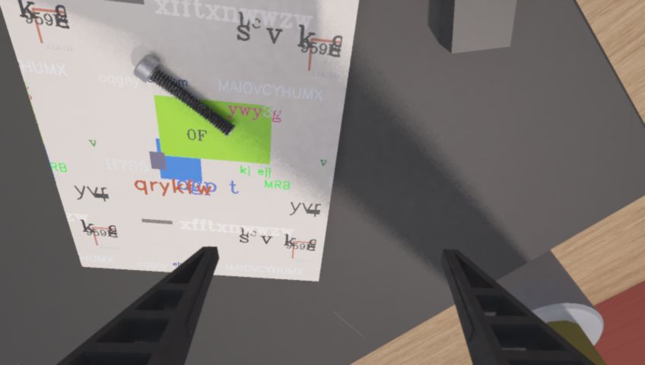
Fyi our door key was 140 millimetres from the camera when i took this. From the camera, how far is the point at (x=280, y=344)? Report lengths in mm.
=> 361 millimetres
